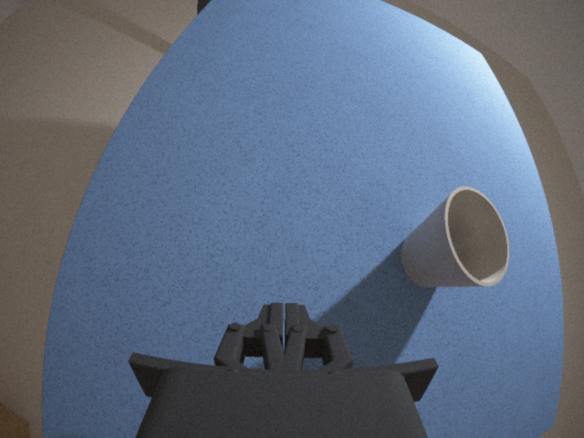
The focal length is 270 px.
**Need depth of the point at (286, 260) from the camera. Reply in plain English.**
Maybe 9 inches.

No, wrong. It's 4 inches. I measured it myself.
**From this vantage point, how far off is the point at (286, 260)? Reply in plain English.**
The camera is 4 inches from the point at (286, 260).

